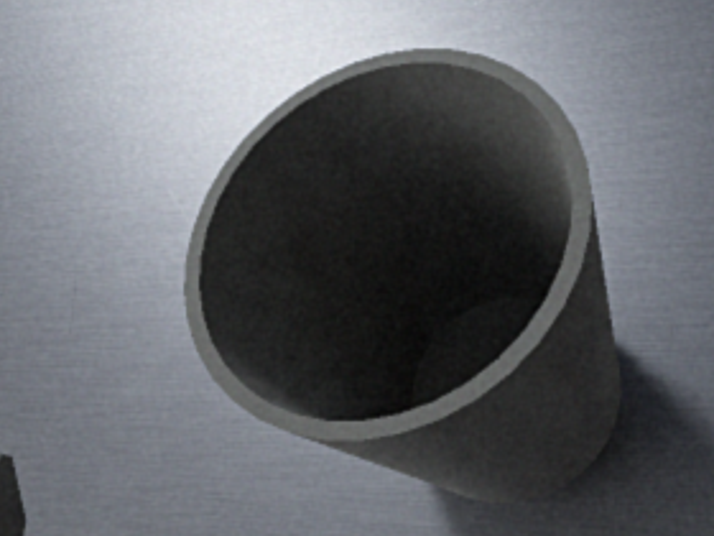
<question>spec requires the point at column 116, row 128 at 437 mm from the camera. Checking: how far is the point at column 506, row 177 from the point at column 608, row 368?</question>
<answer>42 mm.</answer>
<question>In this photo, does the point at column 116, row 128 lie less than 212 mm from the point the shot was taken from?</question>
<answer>Nope.</answer>
